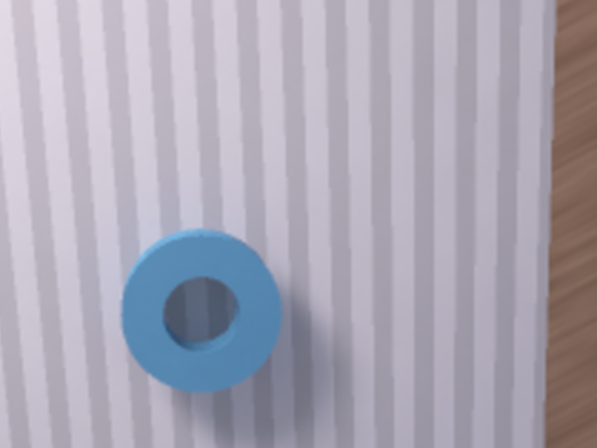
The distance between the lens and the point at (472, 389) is 456 millimeters.
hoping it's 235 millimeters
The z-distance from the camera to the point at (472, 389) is 456 millimeters.
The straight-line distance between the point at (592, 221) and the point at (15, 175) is 247 millimeters.
